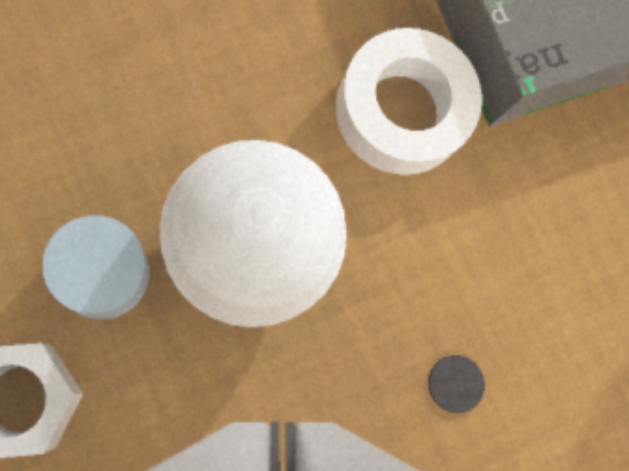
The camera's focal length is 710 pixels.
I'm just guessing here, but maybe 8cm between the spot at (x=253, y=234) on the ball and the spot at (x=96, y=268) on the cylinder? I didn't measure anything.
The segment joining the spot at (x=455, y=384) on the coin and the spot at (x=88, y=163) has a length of 17.3cm.
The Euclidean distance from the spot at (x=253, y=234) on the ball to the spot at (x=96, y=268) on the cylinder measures 6.8cm.
